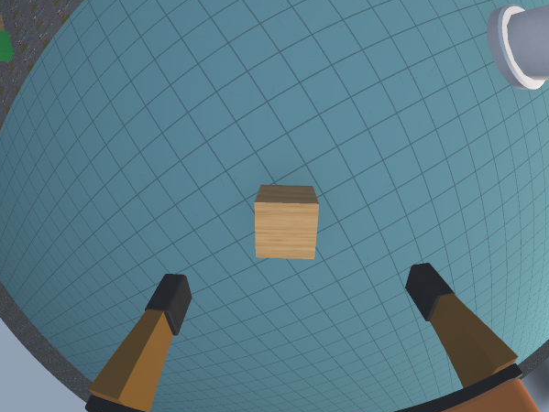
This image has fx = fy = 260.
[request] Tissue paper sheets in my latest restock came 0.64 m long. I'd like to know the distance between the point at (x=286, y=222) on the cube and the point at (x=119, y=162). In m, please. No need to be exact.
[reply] approx. 0.16 m
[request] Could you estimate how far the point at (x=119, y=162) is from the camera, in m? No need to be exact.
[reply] approx. 0.21 m
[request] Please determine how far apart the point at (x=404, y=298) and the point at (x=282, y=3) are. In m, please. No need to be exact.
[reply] approx. 0.31 m
